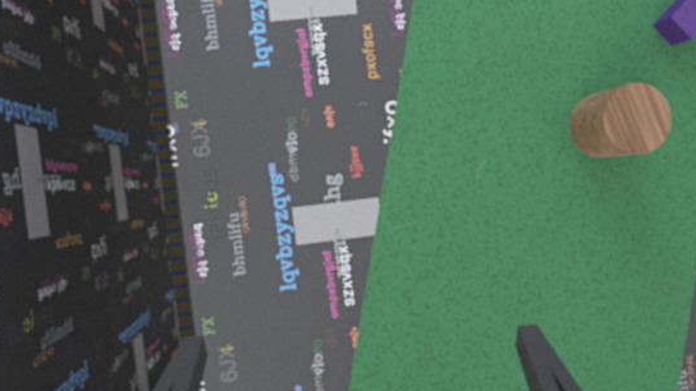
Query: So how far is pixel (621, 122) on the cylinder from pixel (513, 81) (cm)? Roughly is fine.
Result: 8
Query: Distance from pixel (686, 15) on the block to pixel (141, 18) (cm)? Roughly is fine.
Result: 110
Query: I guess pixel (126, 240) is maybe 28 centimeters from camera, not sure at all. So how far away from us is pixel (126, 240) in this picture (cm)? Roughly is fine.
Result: 95
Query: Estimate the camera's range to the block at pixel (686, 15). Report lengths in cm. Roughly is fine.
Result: 41
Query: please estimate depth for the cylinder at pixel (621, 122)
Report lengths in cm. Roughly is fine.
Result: 38
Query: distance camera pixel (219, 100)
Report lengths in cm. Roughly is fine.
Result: 41
